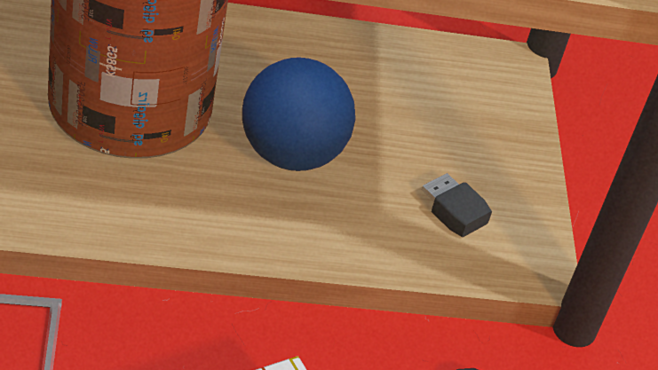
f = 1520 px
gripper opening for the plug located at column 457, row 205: 1.9 cm
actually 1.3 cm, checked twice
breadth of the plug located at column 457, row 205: 1.3 cm
